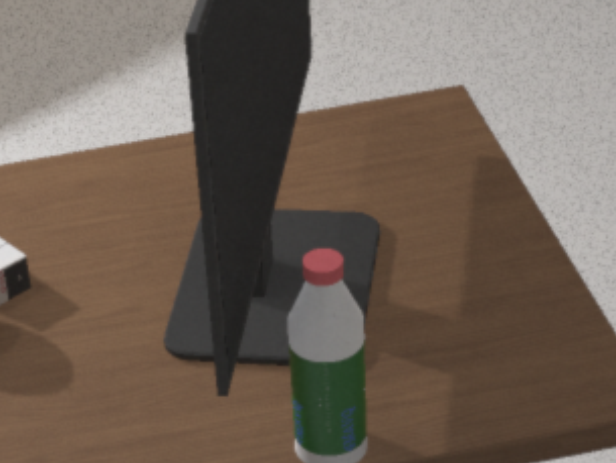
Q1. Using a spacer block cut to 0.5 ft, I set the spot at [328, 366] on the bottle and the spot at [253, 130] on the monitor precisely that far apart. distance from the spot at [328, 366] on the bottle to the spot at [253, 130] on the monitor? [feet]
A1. 0.5

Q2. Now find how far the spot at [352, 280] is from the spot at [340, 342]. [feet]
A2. 0.6

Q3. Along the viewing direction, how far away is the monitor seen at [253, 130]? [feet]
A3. 3.7

